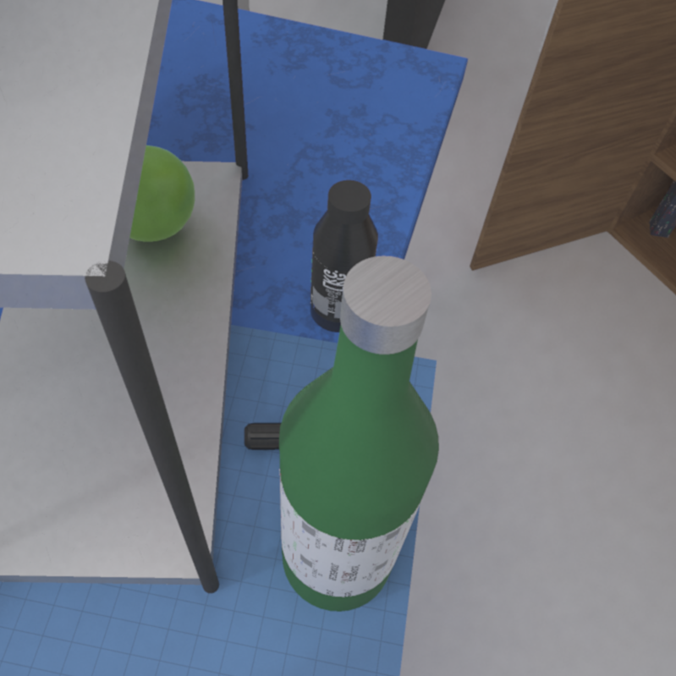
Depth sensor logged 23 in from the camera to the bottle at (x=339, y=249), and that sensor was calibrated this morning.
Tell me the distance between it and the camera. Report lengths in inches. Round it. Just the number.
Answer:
23
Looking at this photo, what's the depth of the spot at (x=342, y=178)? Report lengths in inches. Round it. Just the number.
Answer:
31
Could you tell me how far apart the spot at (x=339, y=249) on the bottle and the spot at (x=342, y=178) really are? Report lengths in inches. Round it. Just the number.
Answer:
9
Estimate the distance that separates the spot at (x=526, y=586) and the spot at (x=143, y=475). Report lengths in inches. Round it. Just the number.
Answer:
43
